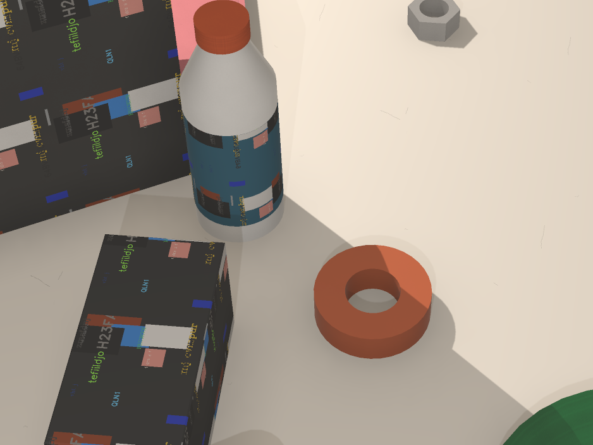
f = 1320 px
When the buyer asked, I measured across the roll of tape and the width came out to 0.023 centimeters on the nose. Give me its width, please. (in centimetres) I think there's been a mix-up: it looks like 6.6 centimeters, not 0.023 centimeters.
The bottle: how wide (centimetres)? 5.3 centimeters.
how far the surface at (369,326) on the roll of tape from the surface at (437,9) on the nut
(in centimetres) 29.1 centimeters.
